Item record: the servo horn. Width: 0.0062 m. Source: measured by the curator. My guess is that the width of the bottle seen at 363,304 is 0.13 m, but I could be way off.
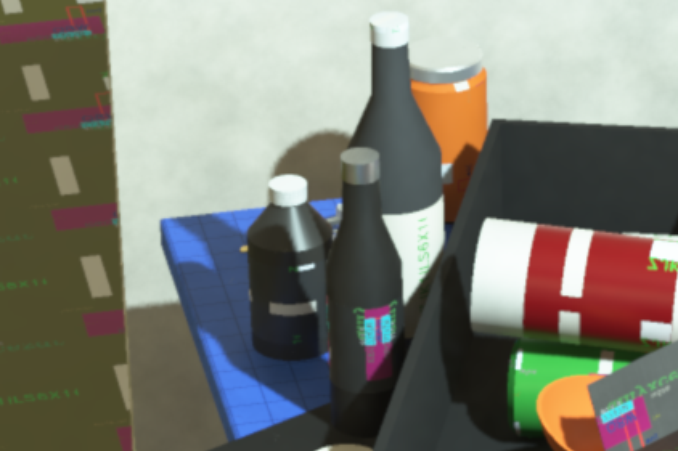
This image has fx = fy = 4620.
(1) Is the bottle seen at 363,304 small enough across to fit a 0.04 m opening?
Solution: no
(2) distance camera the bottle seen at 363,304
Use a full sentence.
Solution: The camera sees the bottle seen at 363,304 at a depth of 3.56 m.
